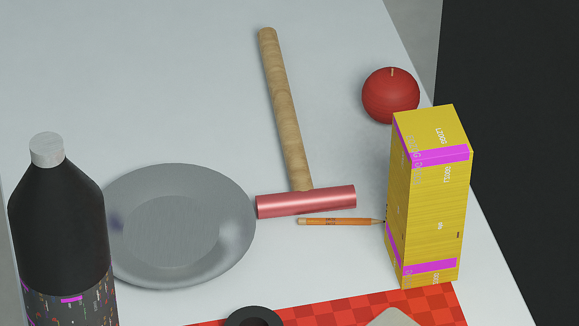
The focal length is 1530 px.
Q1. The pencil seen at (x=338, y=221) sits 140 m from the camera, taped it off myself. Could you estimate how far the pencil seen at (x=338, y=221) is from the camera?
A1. I think there's been a mix-up: it looks like 1.68 m, not 140 m.

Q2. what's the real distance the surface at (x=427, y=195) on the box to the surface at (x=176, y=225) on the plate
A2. Approximately 0.31 m

